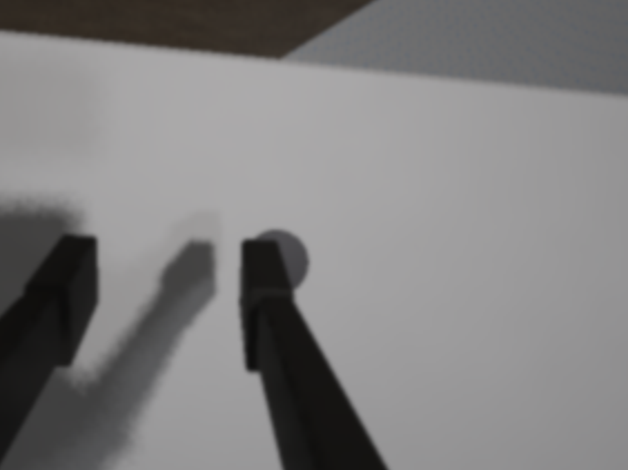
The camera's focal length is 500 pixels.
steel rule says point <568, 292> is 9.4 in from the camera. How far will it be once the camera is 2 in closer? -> That would be 7.4 in.
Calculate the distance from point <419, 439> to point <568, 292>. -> 3.3 in
